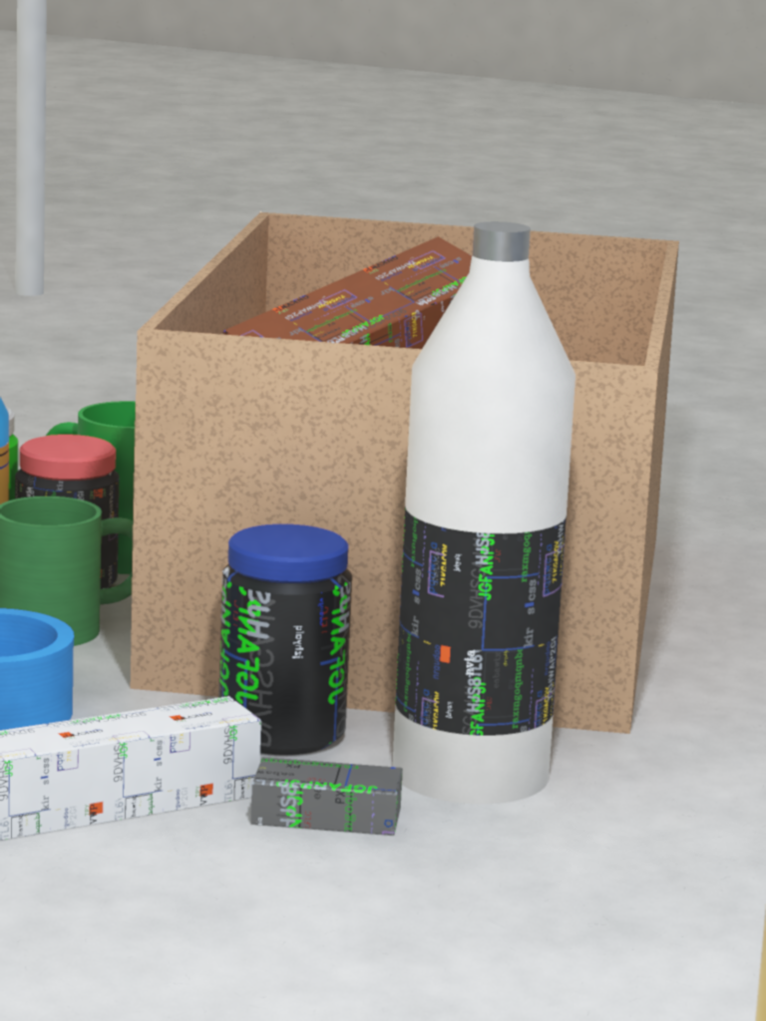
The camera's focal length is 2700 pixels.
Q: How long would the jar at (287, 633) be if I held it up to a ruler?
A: 0.13 meters.
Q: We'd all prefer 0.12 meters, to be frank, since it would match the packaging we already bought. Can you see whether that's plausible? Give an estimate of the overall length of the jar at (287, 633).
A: 0.13 meters.
